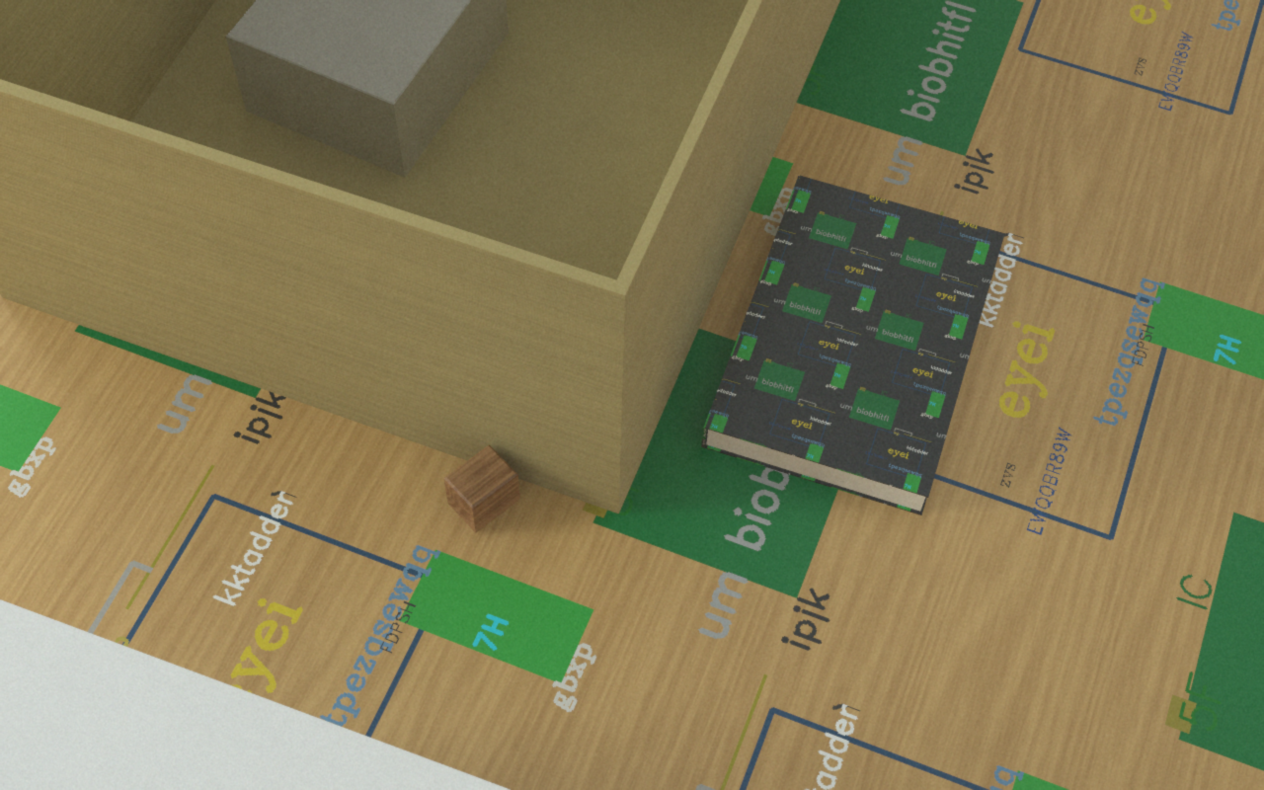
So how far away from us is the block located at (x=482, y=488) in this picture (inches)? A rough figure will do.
37
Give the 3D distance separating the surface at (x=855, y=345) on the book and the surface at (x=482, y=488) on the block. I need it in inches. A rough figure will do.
9
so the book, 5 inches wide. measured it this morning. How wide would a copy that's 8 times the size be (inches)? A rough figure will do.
40
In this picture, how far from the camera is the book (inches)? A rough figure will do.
38
